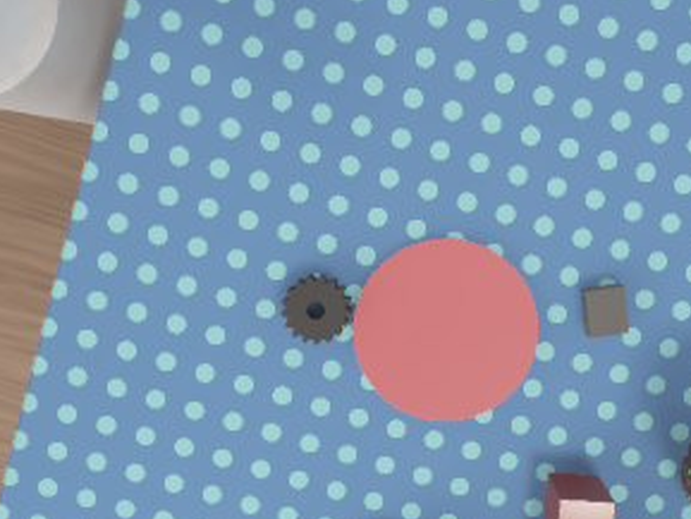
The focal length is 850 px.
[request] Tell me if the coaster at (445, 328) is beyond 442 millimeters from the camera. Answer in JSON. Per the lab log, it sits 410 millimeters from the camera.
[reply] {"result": false}
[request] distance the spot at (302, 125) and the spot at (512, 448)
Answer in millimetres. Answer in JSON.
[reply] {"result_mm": 190}
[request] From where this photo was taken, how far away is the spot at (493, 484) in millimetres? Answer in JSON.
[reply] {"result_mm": 420}
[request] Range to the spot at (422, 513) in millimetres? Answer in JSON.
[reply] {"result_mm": 424}
